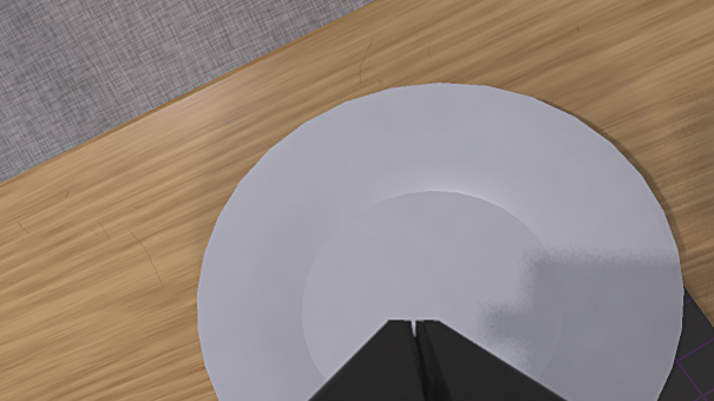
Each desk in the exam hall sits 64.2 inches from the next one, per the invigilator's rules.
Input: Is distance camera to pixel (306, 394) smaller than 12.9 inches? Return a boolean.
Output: true
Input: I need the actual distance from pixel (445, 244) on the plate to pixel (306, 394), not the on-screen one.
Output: 3.6 inches
